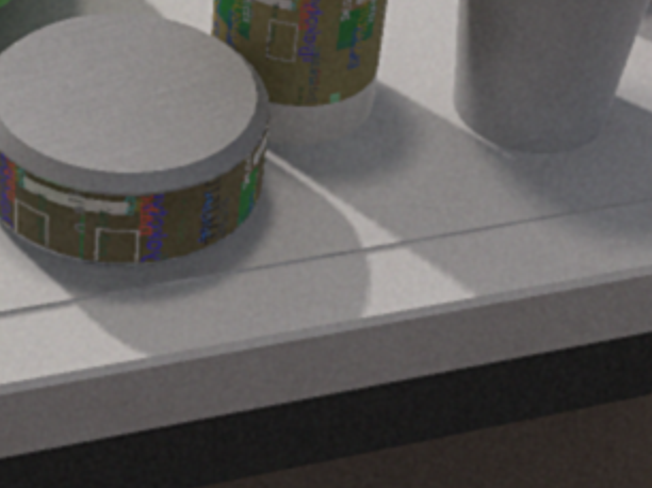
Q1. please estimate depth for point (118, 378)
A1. ~20.5 in

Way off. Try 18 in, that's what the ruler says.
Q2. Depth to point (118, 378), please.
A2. 18 in

